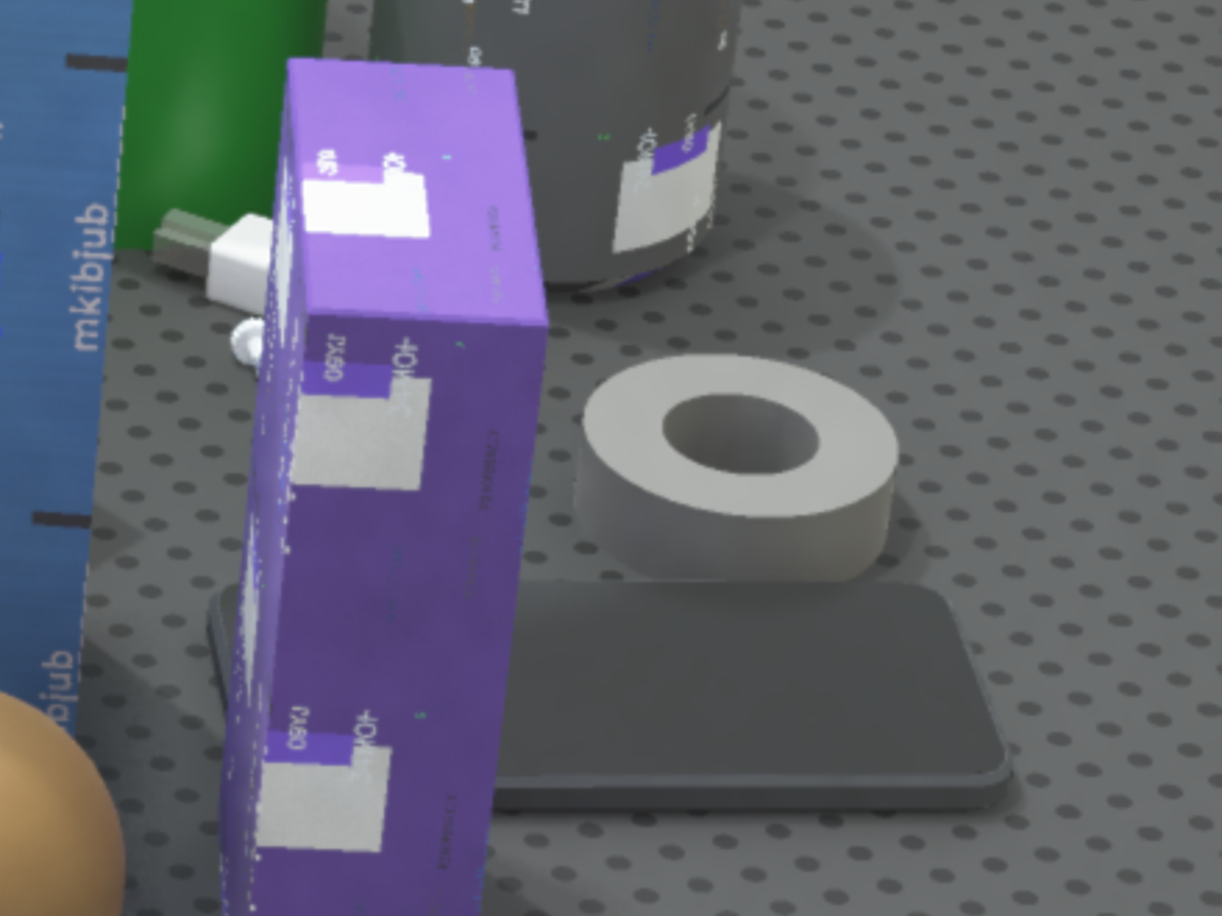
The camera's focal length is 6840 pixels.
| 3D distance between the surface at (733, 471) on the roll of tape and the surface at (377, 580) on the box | 0.267 m |
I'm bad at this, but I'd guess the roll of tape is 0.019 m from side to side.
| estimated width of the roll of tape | 0.063 m |
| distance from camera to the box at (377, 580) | 1.148 m |
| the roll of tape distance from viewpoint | 1.401 m |
